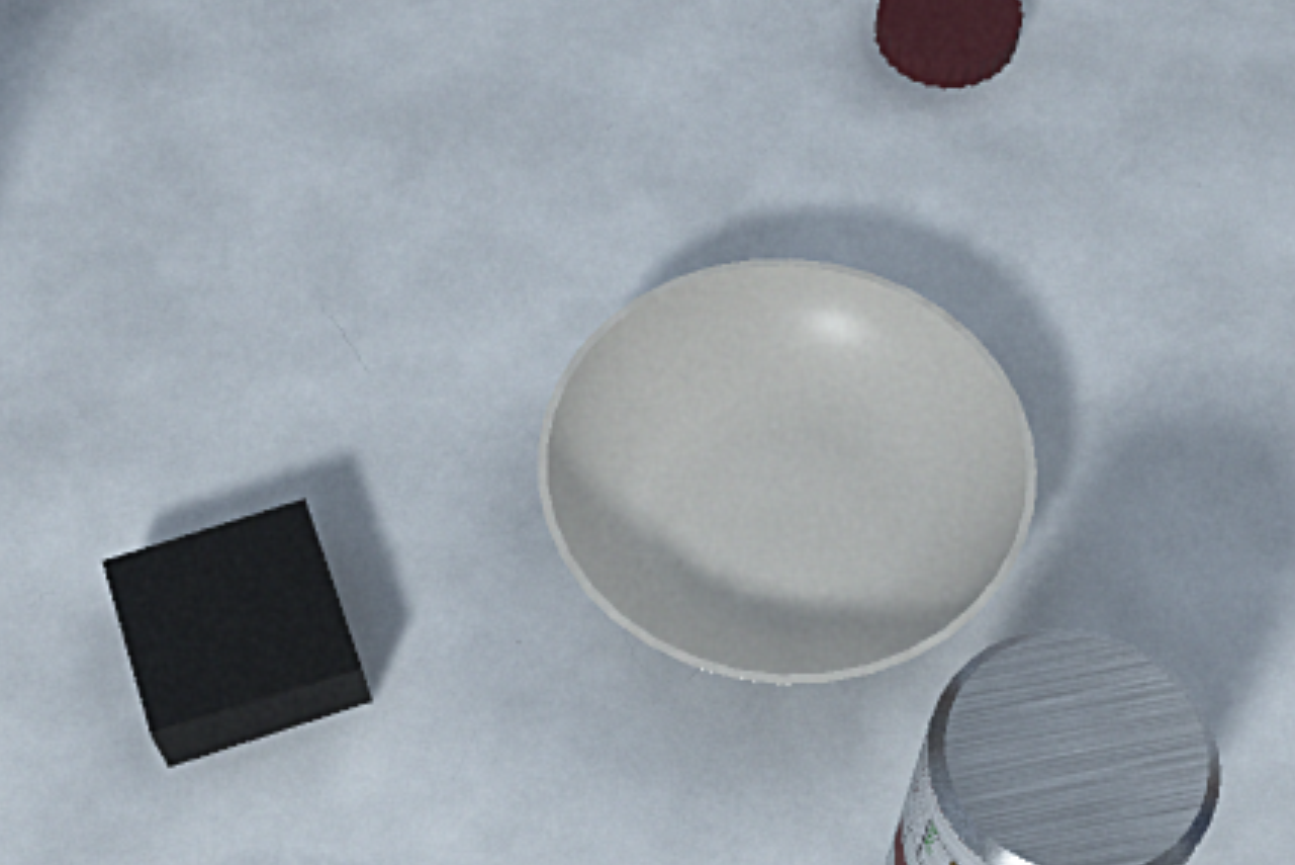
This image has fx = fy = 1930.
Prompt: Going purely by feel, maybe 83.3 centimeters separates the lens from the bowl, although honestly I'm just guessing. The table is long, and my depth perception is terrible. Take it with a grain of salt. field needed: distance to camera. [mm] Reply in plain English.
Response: Seen from the camera, the bowl lies at a depth of 646 mm.

